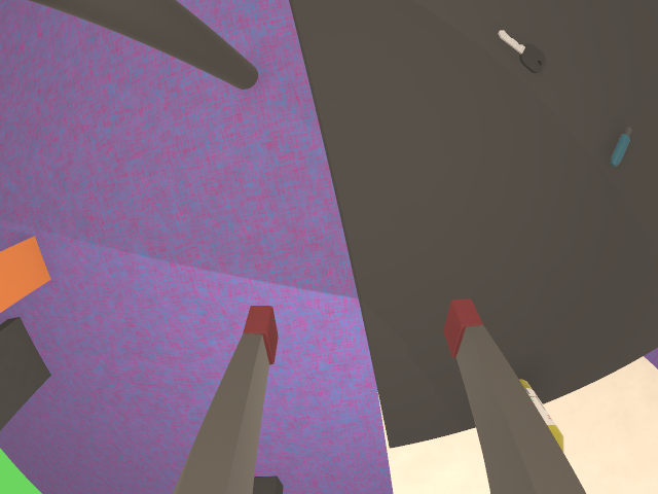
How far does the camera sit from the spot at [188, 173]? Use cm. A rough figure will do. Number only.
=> 106
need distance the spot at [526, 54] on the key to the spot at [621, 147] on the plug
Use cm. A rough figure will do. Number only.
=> 12
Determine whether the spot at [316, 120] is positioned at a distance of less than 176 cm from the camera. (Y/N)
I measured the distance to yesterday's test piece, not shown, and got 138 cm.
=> Y
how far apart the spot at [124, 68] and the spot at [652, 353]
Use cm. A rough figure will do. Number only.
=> 313
